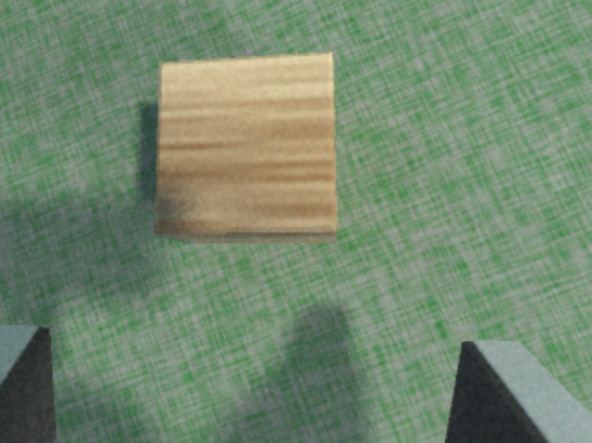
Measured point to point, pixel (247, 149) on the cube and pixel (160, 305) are 2.8 inches apart.
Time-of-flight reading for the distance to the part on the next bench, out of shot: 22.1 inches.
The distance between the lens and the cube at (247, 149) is 5.4 inches.
